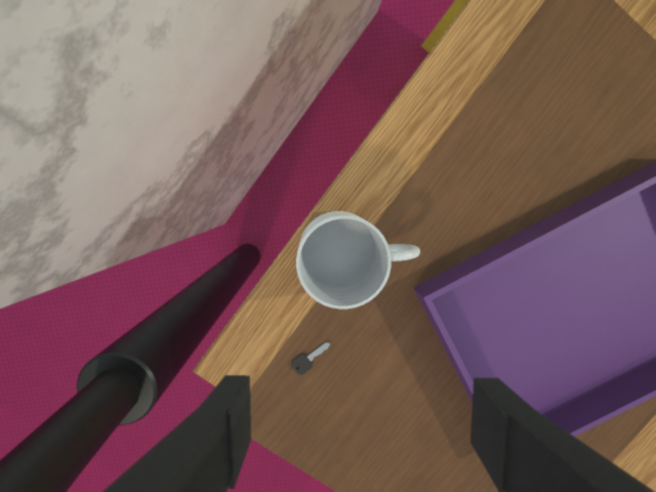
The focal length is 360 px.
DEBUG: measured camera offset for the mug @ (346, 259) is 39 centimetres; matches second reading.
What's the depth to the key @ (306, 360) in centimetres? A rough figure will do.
around 41 centimetres
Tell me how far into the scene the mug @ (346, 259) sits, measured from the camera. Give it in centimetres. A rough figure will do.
39 centimetres
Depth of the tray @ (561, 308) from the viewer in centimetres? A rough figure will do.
around 41 centimetres
